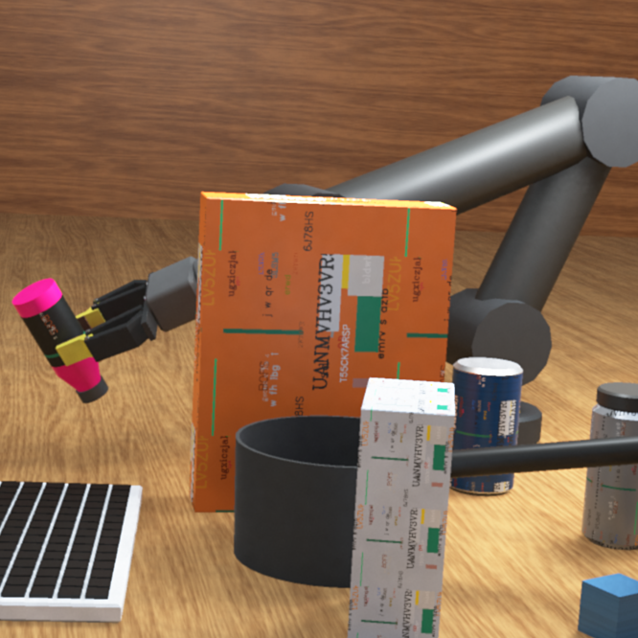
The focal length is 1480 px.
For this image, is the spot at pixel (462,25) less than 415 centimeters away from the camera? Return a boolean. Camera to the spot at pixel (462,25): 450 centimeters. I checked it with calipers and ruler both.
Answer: False.
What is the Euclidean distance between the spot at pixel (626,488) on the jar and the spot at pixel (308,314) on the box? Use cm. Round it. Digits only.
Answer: 36
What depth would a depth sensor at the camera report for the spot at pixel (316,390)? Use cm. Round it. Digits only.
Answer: 150
